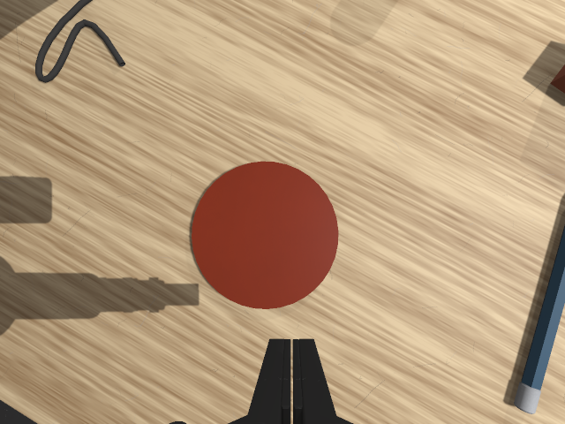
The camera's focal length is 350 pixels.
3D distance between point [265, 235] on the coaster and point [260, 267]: 20 millimetres.
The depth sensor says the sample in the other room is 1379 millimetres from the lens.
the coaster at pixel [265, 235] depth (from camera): 219 millimetres.
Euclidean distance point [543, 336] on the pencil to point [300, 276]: 145 millimetres.
